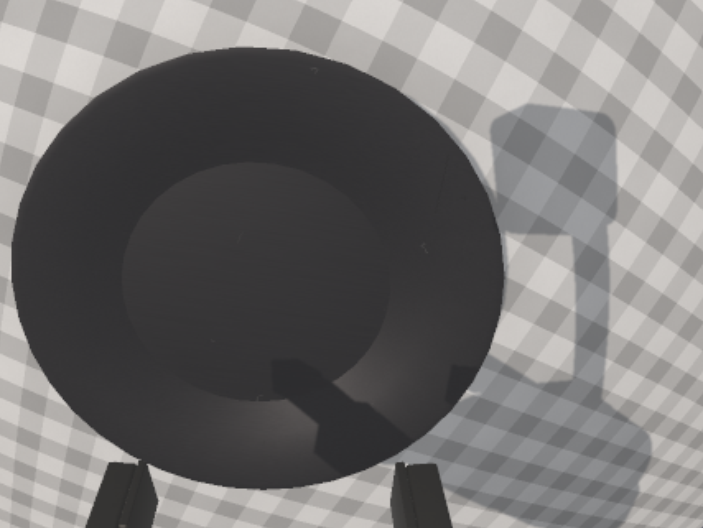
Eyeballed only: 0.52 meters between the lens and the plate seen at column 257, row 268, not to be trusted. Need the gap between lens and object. 0.18 meters
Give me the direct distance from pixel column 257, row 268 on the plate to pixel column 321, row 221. 0.03 meters
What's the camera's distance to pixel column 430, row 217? 0.17 meters
